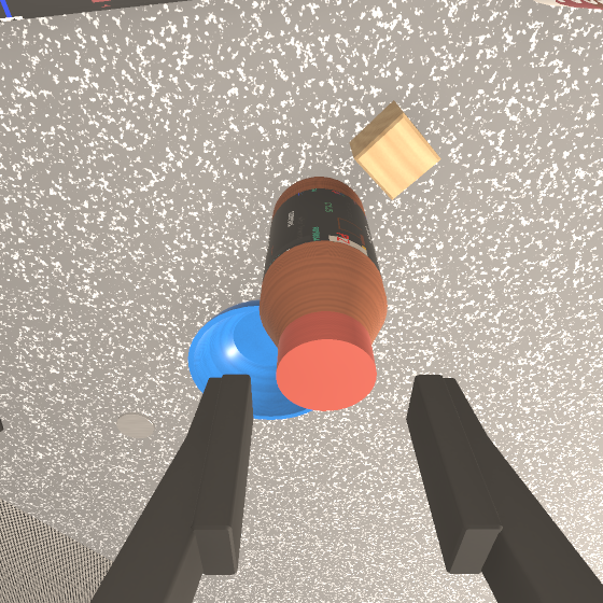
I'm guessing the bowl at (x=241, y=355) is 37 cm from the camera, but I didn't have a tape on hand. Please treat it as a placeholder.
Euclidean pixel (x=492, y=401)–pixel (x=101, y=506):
32.4 cm
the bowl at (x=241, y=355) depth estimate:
26.5 cm
